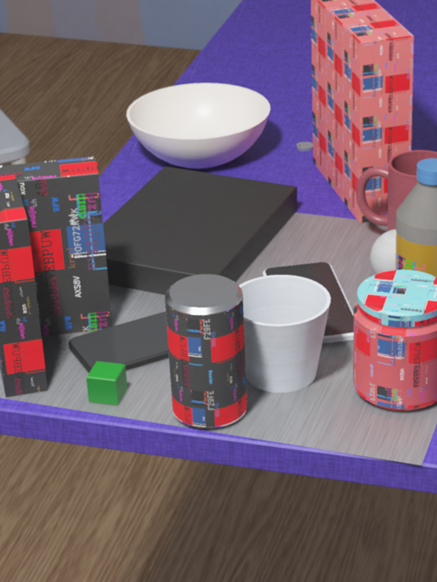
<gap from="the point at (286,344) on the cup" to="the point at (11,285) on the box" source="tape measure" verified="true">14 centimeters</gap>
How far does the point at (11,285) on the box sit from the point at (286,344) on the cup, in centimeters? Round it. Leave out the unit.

14

